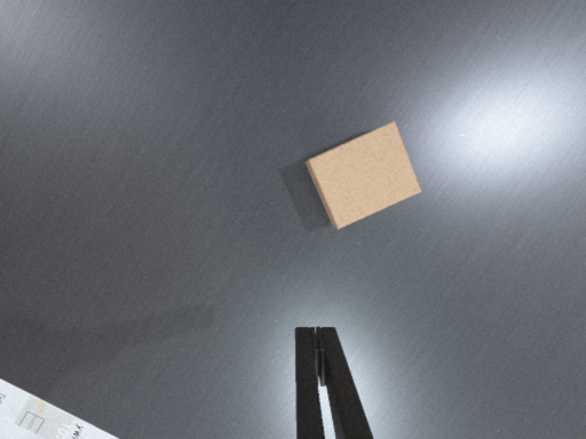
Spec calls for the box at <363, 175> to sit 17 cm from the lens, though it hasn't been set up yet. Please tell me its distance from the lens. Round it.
18 cm.

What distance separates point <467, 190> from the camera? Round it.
21 cm.

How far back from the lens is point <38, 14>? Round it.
18 cm.

